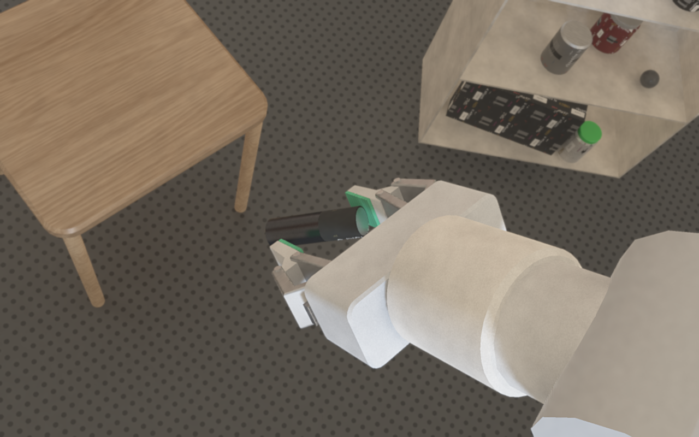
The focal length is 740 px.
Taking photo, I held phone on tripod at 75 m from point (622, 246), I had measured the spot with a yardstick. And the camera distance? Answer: That 75 m doesn't fit this picture. I'd estimate 75.2 in.
